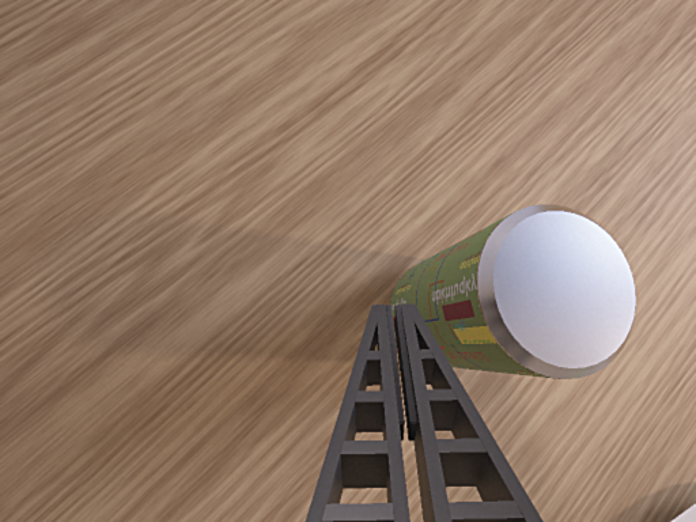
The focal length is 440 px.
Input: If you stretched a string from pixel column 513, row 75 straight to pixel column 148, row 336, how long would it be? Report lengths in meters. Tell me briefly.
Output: ~0.304 meters
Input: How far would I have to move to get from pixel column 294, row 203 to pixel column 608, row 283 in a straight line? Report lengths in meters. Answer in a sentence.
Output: My estimate is 0.177 meters.
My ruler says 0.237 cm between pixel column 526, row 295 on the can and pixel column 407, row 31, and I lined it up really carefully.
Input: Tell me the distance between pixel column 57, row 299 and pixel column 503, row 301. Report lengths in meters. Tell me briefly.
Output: About 0.229 meters apart.
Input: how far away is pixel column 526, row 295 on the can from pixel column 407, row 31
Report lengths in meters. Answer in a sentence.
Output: That 0.237 cm doesn't fit this picture. I'd estimate 0.237 meters.
